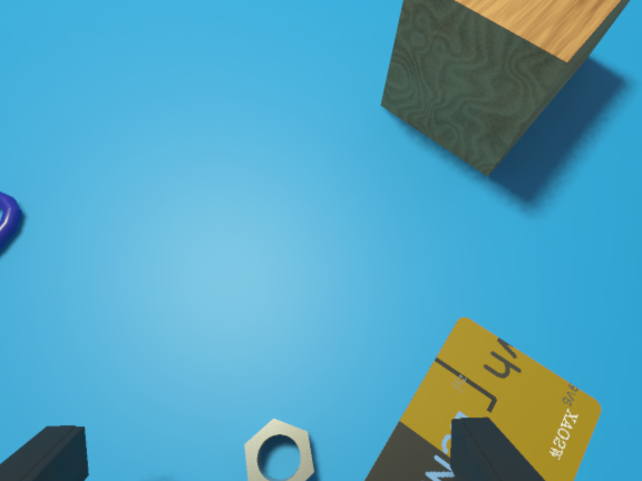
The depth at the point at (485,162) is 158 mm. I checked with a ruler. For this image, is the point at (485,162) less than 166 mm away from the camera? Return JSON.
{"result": true}
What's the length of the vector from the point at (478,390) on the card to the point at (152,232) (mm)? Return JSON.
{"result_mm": 120}
